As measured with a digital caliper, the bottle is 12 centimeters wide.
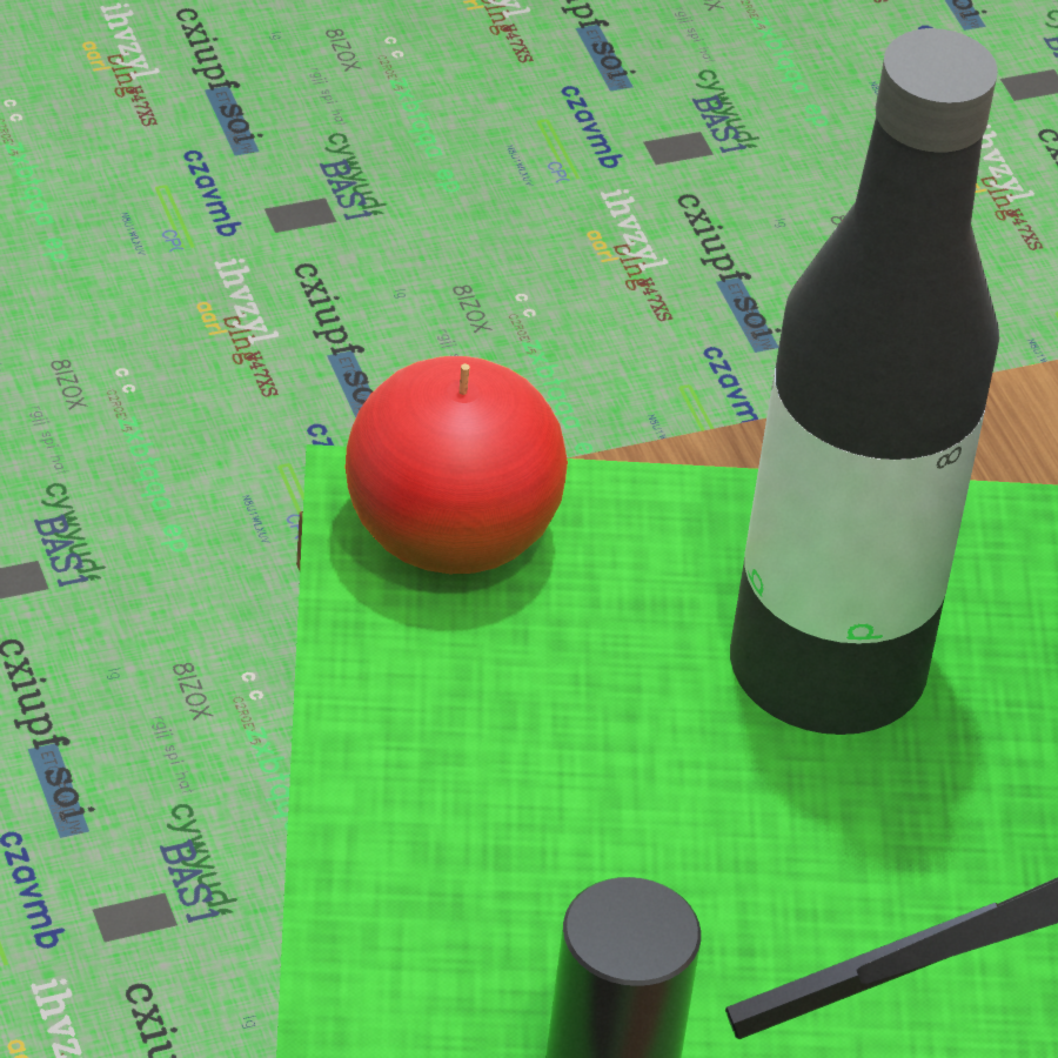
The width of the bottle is 12 centimeters.
